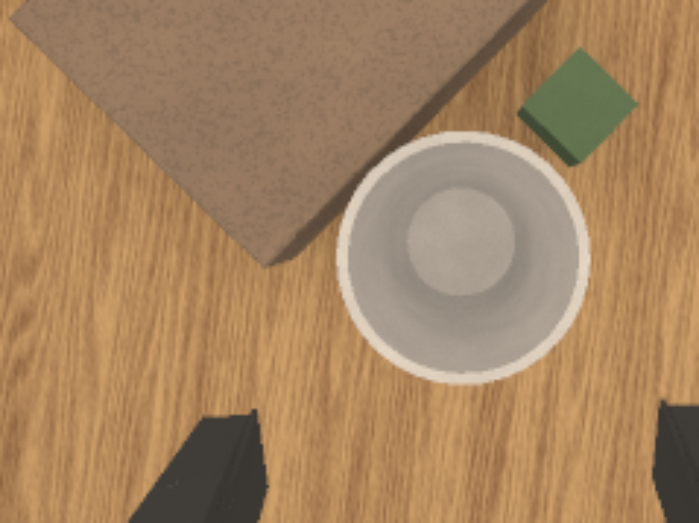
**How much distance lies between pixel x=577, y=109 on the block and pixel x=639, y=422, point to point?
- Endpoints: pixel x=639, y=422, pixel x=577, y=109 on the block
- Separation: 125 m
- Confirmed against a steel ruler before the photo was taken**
About 125 millimetres, going by the photo. Is 125 m a typo?

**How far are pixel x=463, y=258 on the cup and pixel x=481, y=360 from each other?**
88 millimetres.

